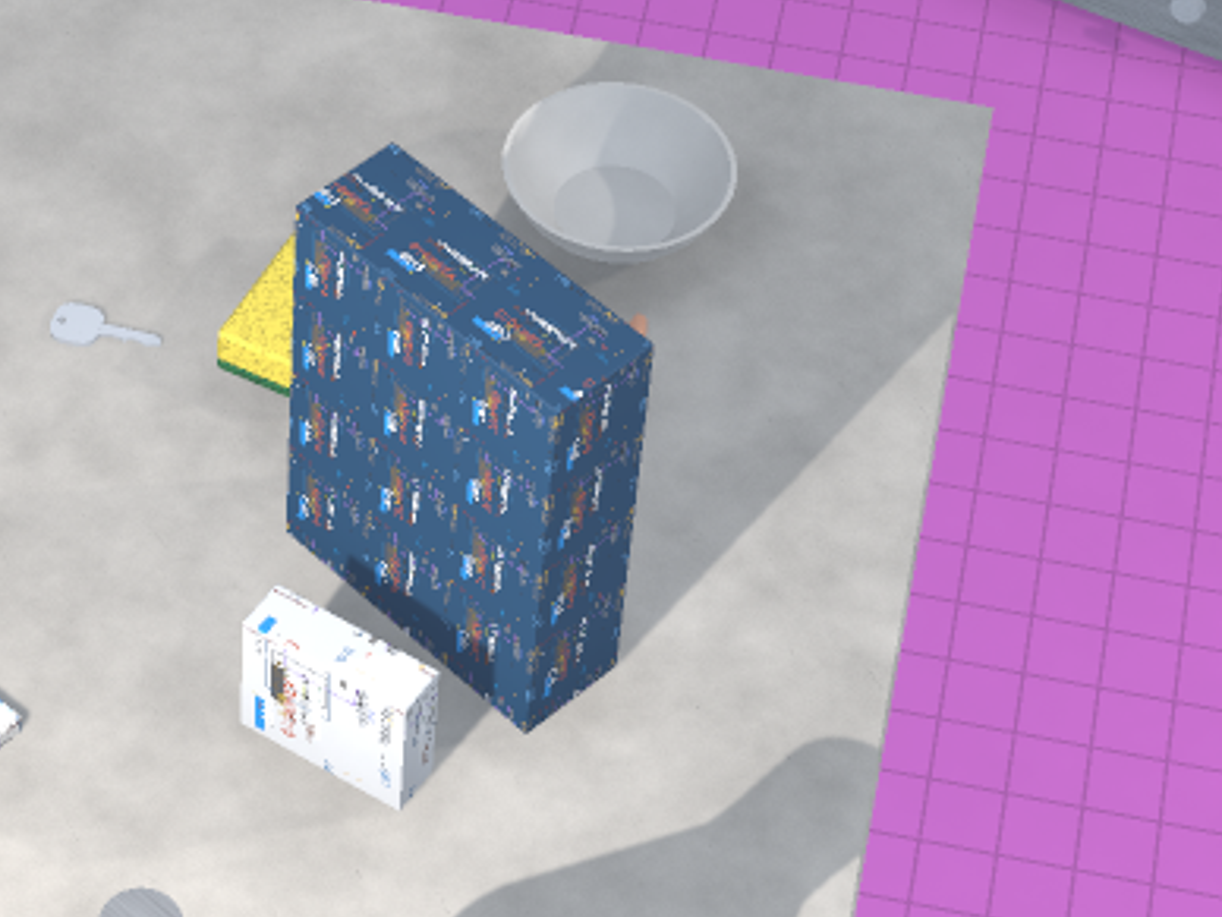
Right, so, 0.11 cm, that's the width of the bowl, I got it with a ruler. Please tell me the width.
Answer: That 0.11 cm doesn't fit this picture. I'd estimate 0.11m.
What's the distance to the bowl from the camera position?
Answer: Its depth is about 2.28m.
